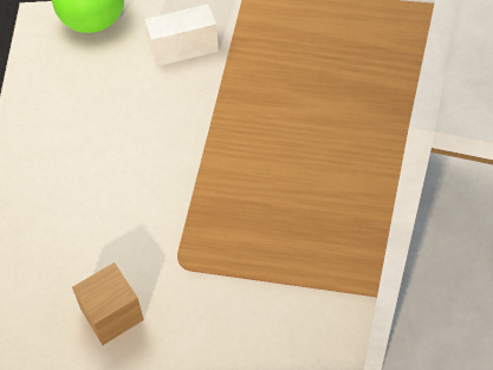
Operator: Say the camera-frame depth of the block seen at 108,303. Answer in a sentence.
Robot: The block seen at 108,303 has a depth from the camera of 695 mm.
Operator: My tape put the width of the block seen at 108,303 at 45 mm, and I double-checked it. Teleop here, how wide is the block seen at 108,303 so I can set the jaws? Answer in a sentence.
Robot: The width of the block seen at 108,303 is 45 mm.
